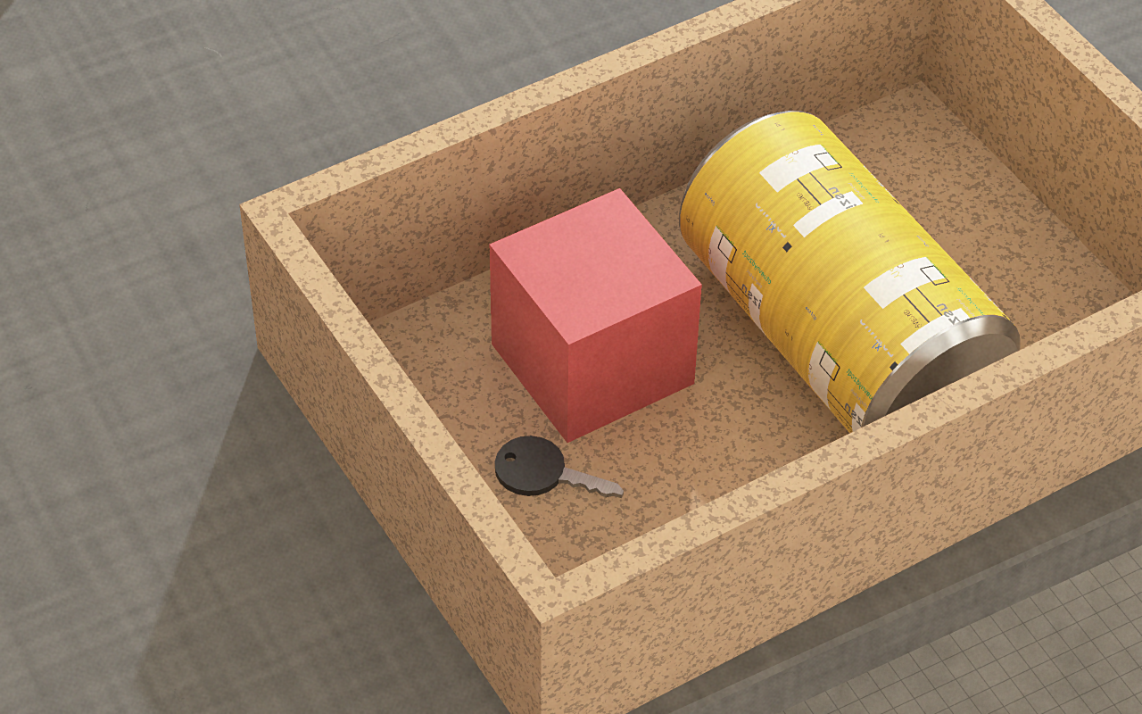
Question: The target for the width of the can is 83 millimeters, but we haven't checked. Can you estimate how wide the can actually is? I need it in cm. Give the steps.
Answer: Distance ≈ 89.0 cm
Edges: (765, 335), (907, 213)
Size in the image = √((907 − 765)² + (335 − 213)²) = 187 px
Focal length ≈ 2570 px
True size = distance × size in the image / focal length = 89.0 × 187 / 2570 = 6.5 cm
